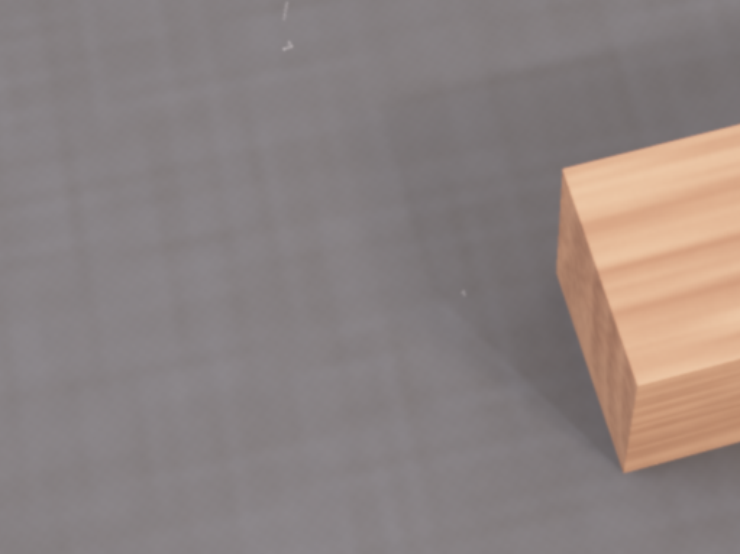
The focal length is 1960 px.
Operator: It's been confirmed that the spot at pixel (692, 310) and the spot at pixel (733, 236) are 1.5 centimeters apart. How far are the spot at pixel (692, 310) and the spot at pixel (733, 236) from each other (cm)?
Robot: From the spot at pixel (692, 310) to the spot at pixel (733, 236) it is 1.5 centimeters.
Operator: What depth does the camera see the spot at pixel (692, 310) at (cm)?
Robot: In camera coordinates, the spot at pixel (692, 310) has a depth of 30.8 centimeters.
